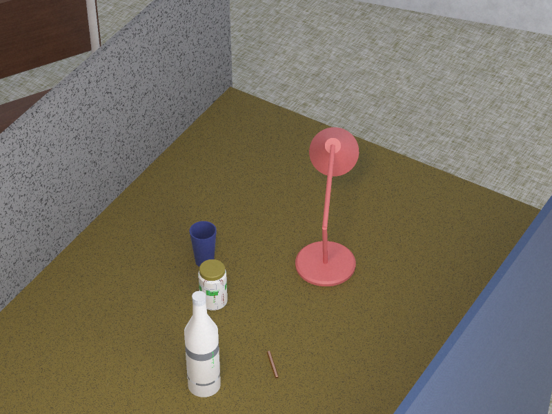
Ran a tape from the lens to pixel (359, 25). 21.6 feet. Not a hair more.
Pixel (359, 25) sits 21.6 feet from the camera.
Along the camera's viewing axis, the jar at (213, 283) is 13.5 feet out.
